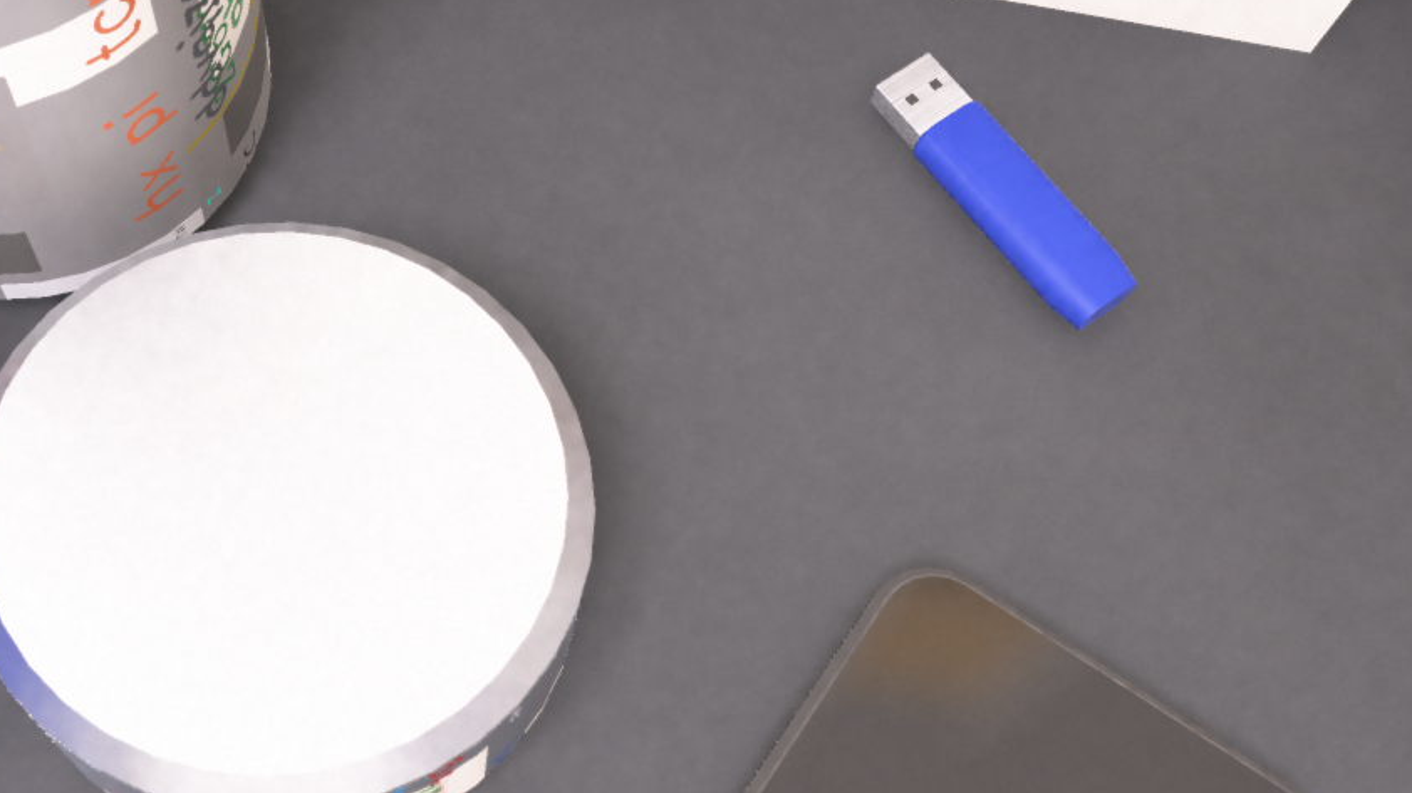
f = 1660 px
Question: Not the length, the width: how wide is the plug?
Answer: It measures about 1.4 centimetres.

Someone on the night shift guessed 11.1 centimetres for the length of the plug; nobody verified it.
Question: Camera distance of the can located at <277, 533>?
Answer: Around 21.7 centimetres.

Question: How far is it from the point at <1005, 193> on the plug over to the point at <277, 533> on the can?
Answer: They're about 13.6 centimetres apart.

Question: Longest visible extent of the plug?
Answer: Around 5.4 centimetres long.

